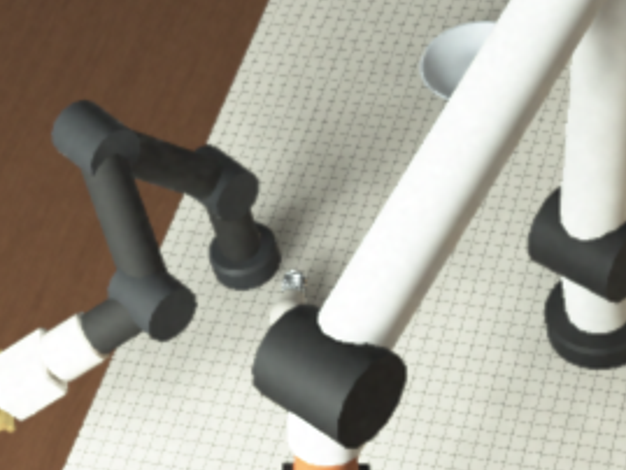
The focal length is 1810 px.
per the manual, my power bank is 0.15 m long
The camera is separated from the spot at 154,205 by 3.1 m.
